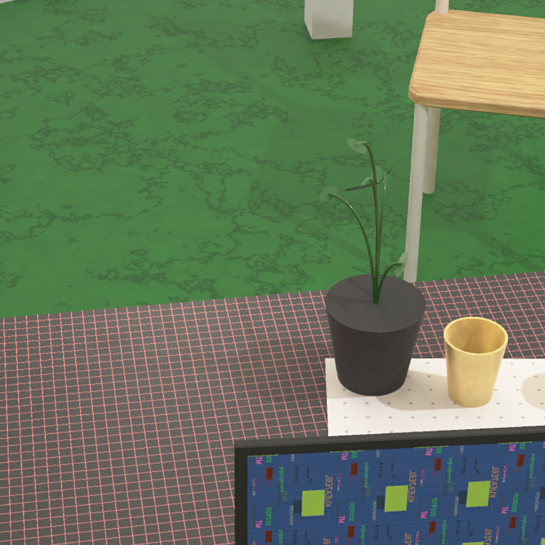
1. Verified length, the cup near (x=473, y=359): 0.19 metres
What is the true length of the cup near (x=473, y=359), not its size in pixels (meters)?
0.19
